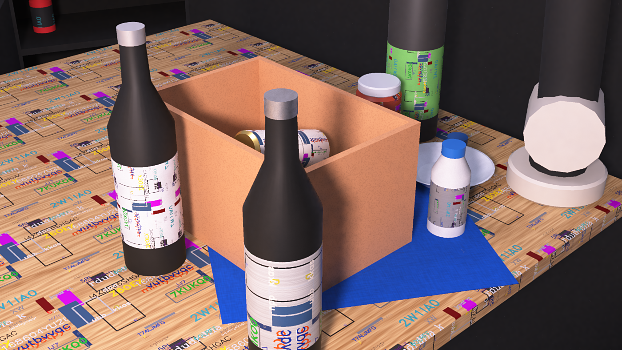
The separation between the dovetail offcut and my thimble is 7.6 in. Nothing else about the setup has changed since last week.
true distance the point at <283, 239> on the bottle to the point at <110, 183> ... 20.4 in.
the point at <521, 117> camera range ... 56.6 in.
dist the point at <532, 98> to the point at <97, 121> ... 27.8 in.
